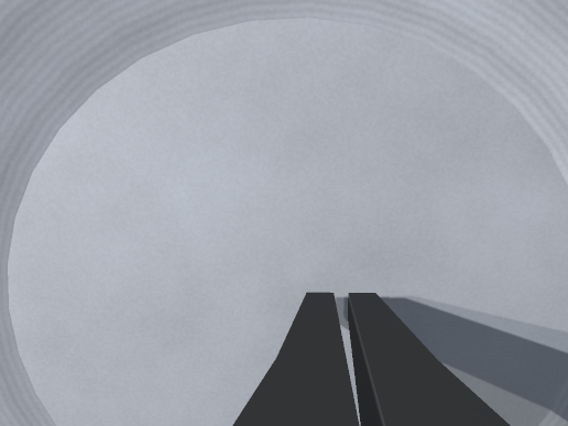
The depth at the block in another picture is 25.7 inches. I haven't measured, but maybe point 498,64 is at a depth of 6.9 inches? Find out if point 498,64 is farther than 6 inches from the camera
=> No
